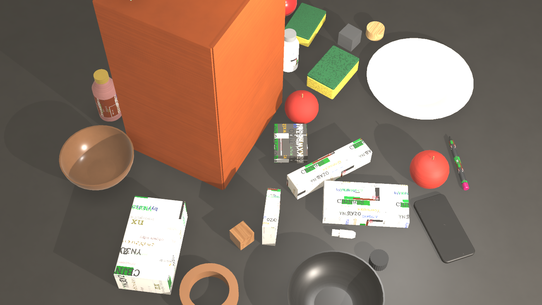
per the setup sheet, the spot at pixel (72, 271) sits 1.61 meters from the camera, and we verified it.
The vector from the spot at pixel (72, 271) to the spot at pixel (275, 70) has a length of 0.64 meters.
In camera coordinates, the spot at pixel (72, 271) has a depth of 1.61 meters.
